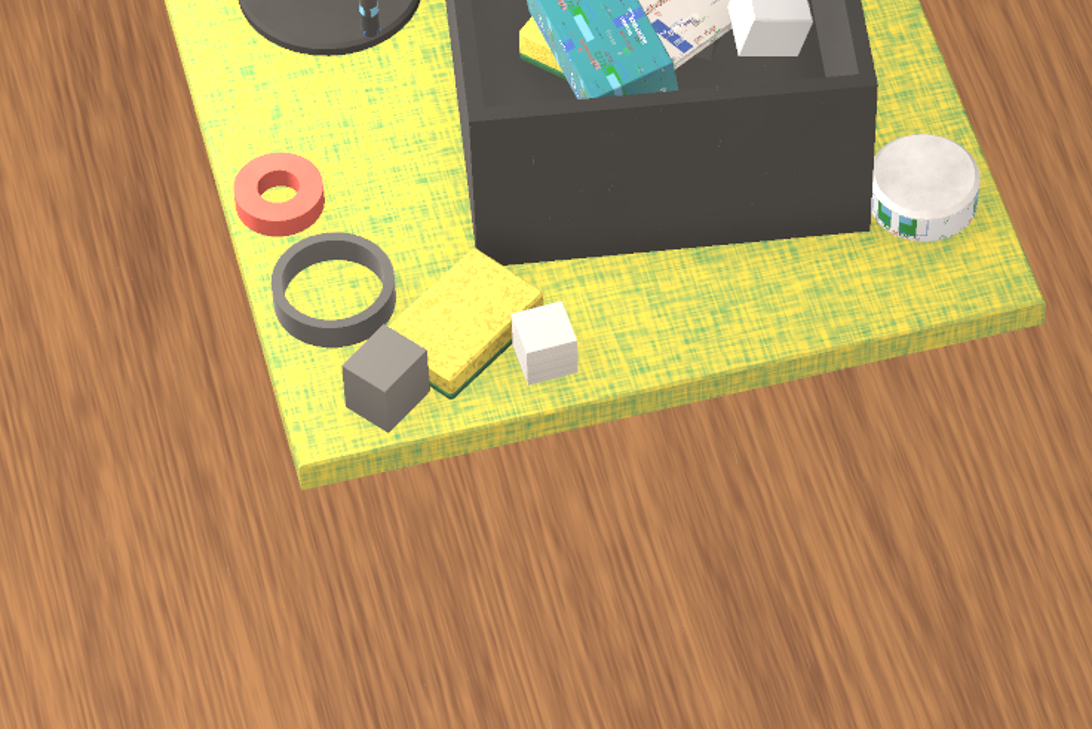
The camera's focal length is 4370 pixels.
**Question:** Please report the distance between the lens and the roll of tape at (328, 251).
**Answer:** Approximately 3.29 meters

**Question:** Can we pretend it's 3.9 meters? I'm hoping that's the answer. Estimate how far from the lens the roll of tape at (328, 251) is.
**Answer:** Approximately 3.29 meters

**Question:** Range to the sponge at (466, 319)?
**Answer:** Approximately 3.24 meters

